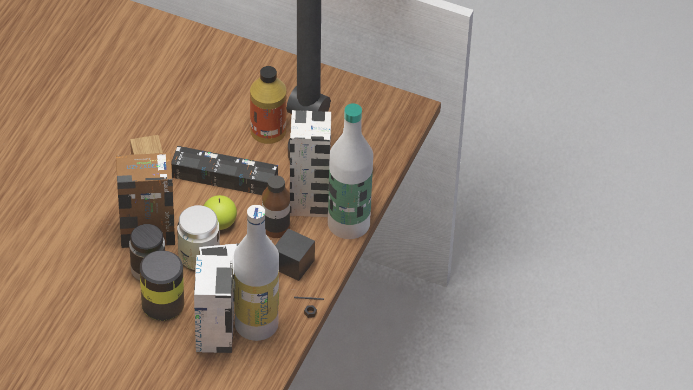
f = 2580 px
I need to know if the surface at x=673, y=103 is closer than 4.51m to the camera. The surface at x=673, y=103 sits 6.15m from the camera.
Nope.

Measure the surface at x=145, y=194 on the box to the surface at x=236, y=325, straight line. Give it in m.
~0.3m.

